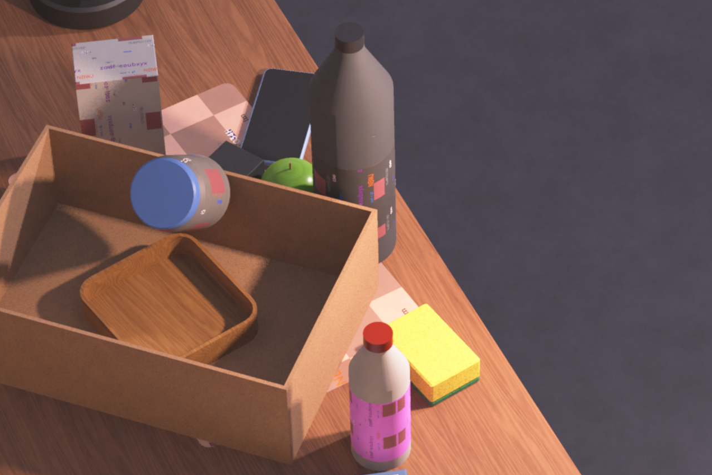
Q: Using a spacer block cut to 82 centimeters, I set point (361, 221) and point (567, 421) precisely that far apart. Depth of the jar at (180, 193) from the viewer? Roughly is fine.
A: 246 centimeters
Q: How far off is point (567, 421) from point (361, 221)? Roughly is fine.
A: 82 centimeters
